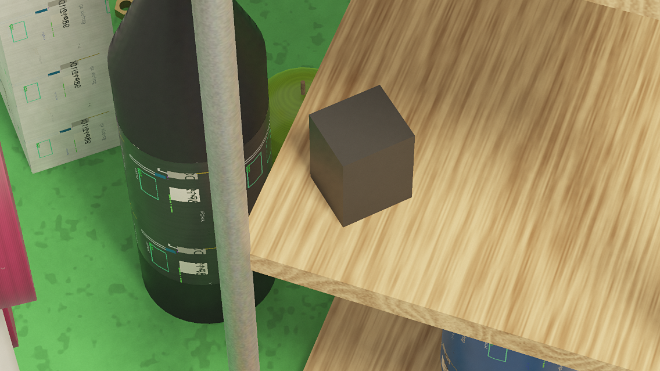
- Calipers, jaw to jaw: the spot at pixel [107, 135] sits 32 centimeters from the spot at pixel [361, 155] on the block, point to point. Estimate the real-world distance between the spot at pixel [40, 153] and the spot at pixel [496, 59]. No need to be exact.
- approx. 30 centimeters
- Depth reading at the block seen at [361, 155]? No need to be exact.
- approx. 66 centimeters
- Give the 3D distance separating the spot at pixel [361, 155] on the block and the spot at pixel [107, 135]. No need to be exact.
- 32 centimeters
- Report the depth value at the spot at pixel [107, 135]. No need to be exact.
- approx. 96 centimeters
